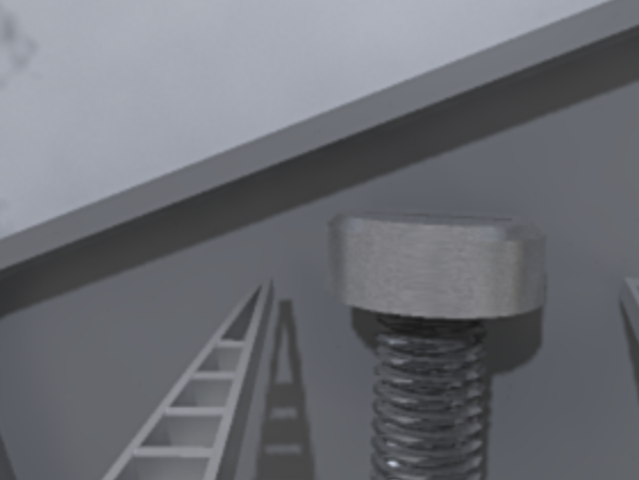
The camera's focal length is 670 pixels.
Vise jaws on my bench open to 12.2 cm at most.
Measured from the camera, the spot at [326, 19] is 14.1 cm away.
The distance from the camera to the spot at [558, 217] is 12.9 cm.
